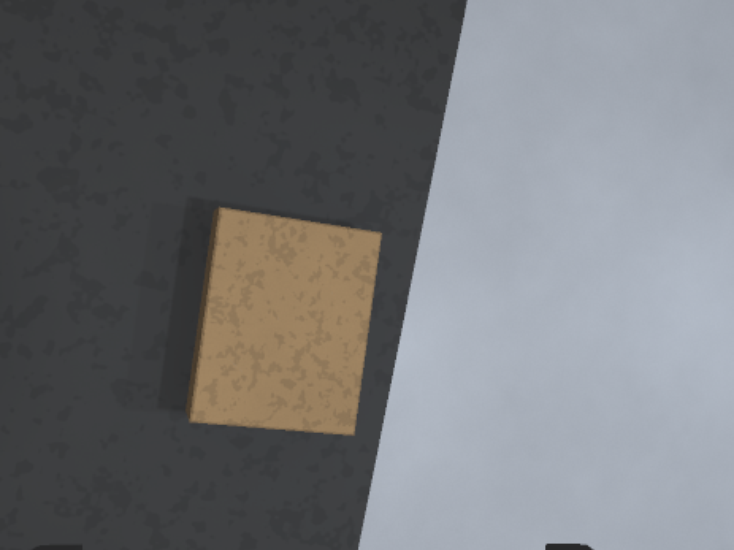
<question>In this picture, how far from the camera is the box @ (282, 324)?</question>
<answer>29.3 cm</answer>
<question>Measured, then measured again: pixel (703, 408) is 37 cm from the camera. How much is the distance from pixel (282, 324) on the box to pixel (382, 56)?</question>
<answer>11.4 cm</answer>
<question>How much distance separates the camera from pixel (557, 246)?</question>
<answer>34.9 cm</answer>
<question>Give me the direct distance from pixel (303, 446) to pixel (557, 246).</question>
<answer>13.3 cm</answer>
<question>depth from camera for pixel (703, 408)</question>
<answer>37 cm</answer>
